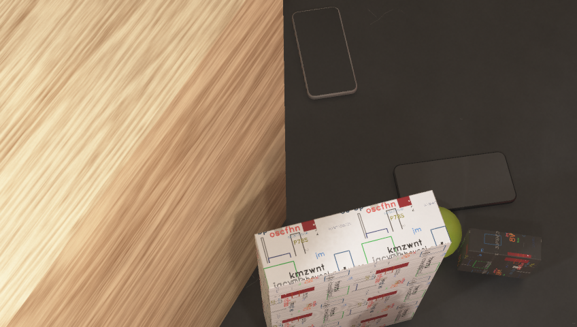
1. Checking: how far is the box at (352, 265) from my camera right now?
76.6 cm
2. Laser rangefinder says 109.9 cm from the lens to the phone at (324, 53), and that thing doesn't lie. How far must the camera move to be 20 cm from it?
89.9 cm
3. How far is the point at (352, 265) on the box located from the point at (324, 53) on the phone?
46.3 cm
